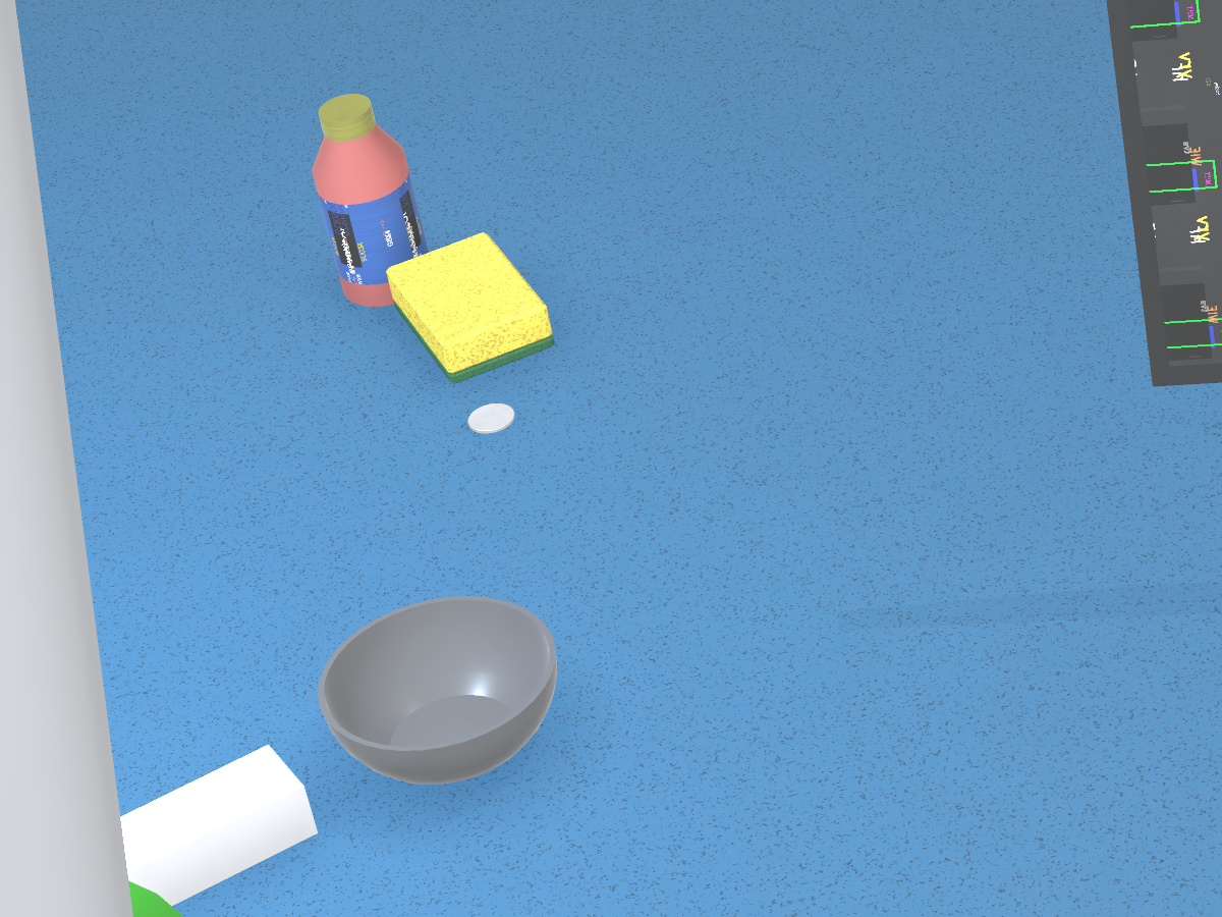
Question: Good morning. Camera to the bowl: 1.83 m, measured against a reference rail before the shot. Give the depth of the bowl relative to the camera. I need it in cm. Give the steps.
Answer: Depth = 183.0 cm (as stated)
There's nothing to calculate: the depth is 183.0 cm.
